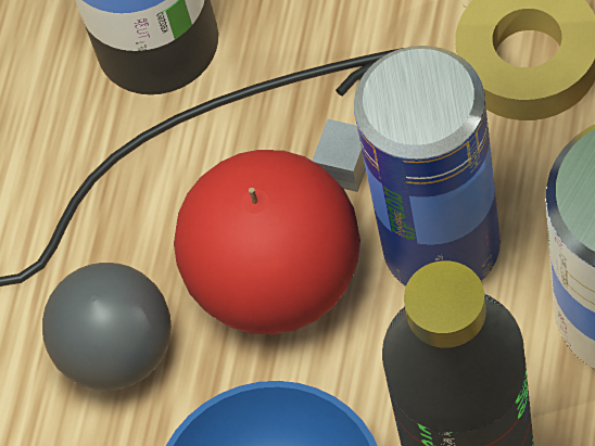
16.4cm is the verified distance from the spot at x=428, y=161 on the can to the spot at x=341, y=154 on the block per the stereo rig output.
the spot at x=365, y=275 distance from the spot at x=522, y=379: 19.3cm
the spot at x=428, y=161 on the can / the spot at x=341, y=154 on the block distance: 16.4cm
